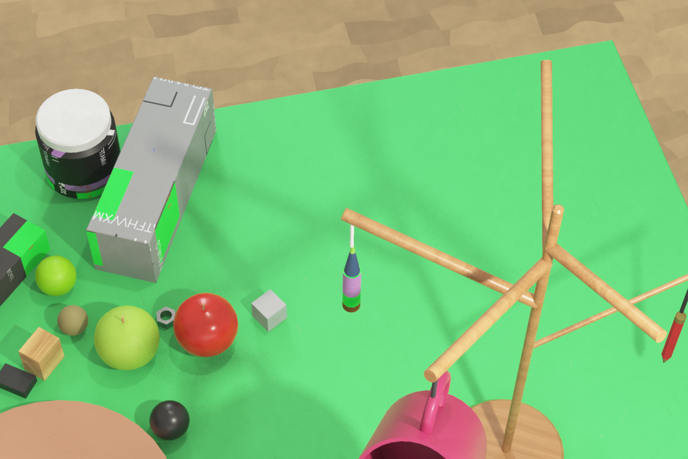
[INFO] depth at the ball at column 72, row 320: 1.52 metres
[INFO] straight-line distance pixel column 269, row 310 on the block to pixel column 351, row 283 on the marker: 0.26 metres
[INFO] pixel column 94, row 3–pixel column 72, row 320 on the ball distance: 1.55 metres
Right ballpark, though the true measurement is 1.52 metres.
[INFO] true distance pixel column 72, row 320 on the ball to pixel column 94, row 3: 1.52 metres
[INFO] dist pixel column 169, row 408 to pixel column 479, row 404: 0.3 metres
